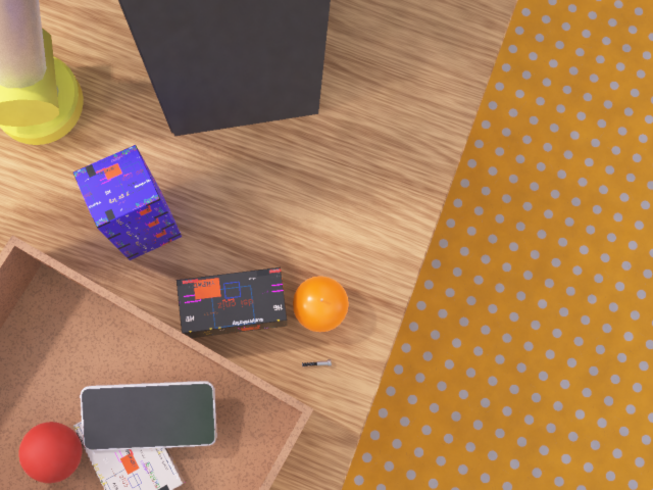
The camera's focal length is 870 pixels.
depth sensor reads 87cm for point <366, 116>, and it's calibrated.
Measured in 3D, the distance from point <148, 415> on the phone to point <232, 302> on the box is 12.5cm.
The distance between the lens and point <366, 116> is 87cm.
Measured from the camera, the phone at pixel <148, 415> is 77.1cm away.
